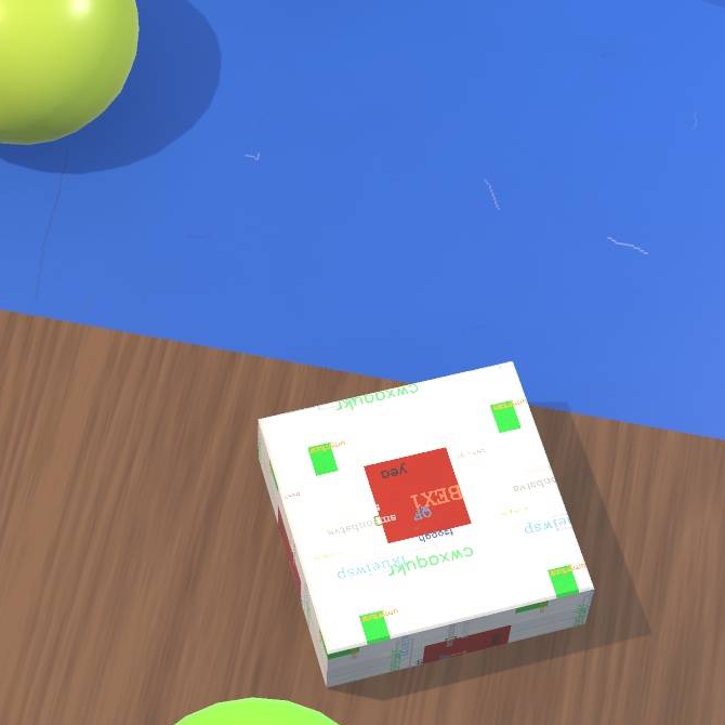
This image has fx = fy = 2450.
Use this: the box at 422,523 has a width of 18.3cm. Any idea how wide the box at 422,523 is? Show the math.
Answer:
Actual span = 18.3 cm (given)
There's nothing to calculate: the width is 18.3 cm.
